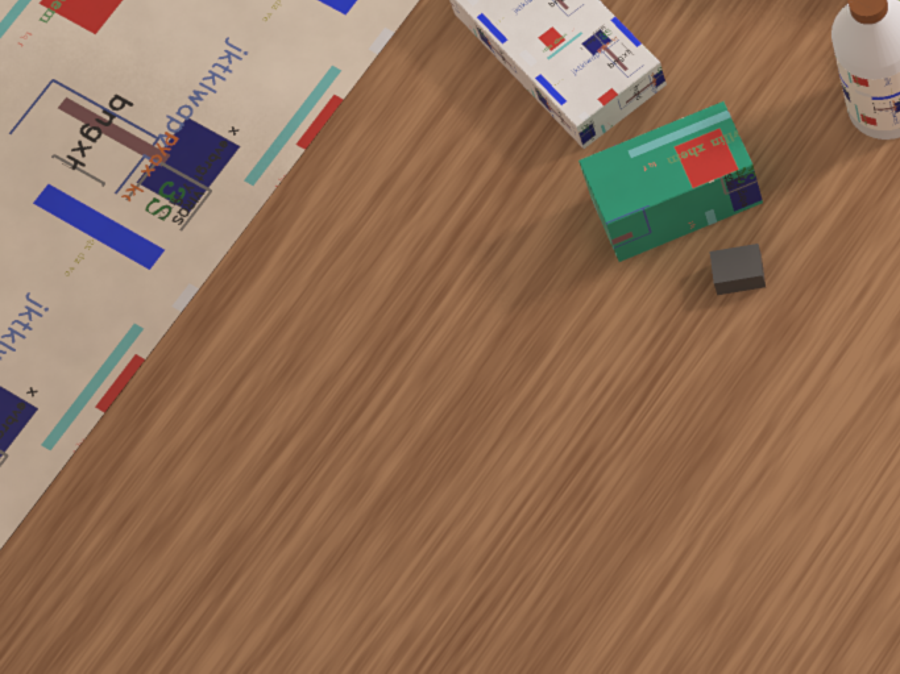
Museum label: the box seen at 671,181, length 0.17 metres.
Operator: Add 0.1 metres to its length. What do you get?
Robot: 0.27 metres
